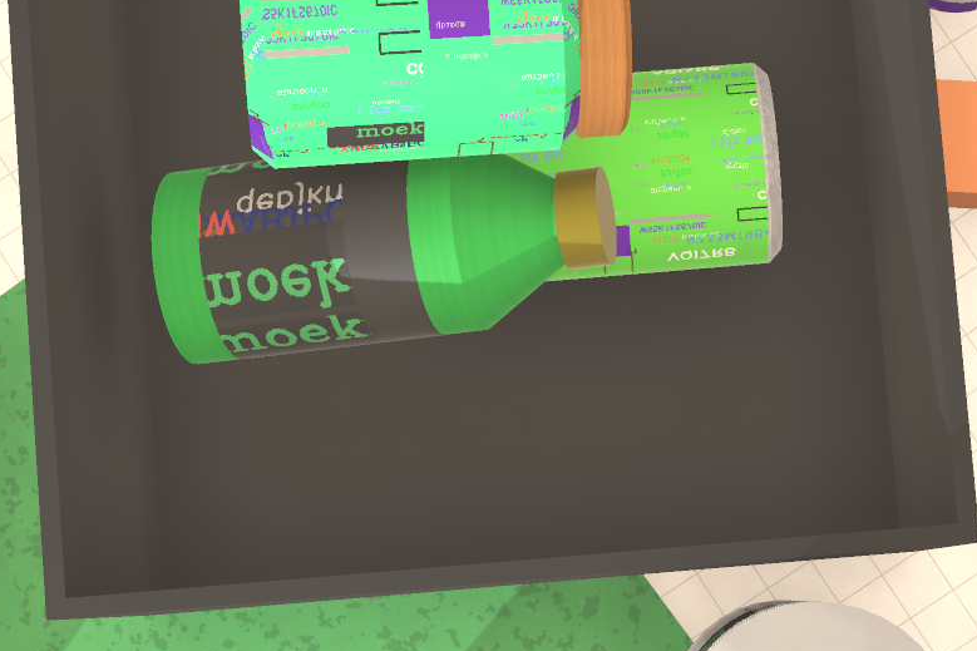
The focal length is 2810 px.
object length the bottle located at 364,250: 13.9 cm.
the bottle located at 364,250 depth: 83.7 cm.
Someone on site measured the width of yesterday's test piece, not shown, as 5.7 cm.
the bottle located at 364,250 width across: 5.4 cm.
